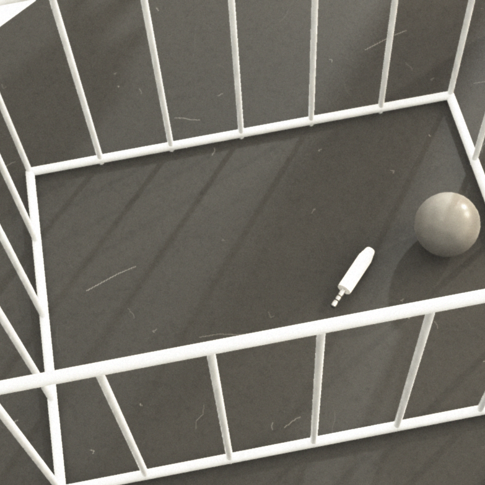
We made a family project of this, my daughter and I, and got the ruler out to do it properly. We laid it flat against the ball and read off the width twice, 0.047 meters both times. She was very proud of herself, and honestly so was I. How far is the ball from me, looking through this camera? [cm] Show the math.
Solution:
True span = 4.7 cm (from the question)
Endpoints: (424, 247), (470, 201)
Apparent span = sqrt((470 - 424)^2 + (247 - 201)^2) = 65 px
Focal length ≈ 950 px
Depth = focal length * true span / apparent span = 950 * 4.7 / 65 = 68.7 cm
